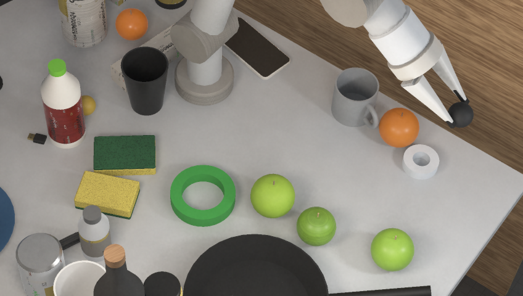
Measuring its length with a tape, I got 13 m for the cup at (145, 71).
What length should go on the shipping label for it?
Roughly 0.13 m. The 13 m figure must have the wrong number or unit.
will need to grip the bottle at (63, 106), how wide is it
0.07 m
